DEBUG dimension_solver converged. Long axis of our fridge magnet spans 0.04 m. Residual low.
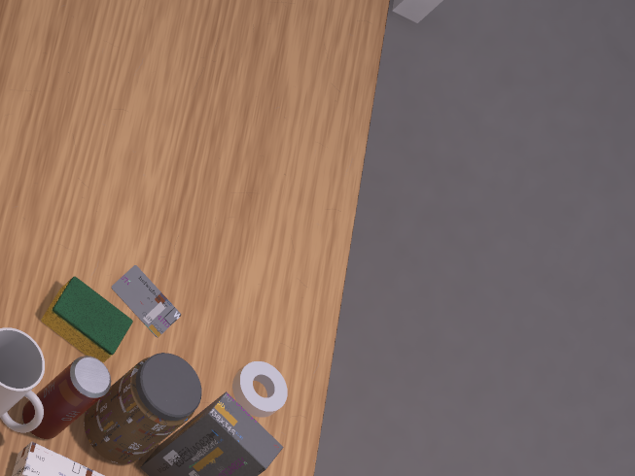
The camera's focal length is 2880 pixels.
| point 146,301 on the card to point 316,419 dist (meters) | 0.27 |
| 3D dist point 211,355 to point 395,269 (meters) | 1.3 |
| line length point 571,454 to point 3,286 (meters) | 1.66 |
